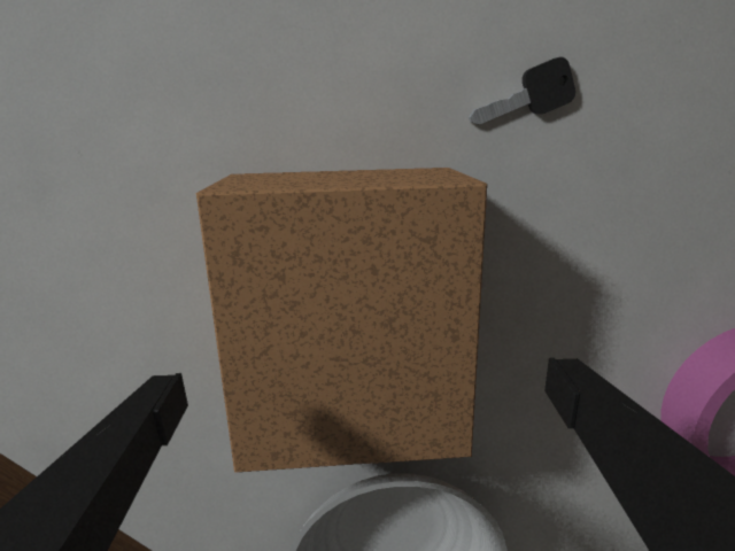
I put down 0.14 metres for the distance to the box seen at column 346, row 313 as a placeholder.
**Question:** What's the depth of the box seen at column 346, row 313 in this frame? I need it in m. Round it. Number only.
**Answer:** 0.16

